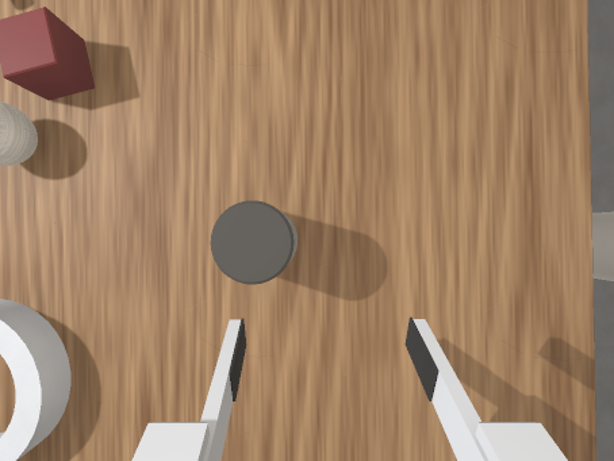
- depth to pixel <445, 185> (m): 0.209
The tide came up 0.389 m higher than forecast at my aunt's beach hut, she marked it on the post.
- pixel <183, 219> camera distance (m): 0.21
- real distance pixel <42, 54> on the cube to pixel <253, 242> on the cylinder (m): 0.167
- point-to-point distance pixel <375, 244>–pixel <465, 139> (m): 0.088
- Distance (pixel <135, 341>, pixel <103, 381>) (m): 0.036
